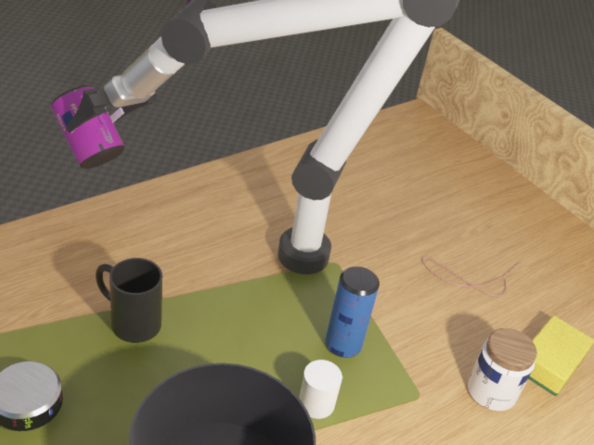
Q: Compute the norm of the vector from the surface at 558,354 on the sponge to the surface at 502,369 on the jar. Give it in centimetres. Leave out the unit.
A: 13.7
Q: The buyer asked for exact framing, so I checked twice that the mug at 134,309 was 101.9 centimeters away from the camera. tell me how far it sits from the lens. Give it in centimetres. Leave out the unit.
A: 101.9
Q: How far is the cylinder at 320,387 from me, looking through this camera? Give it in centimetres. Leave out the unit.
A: 97.3
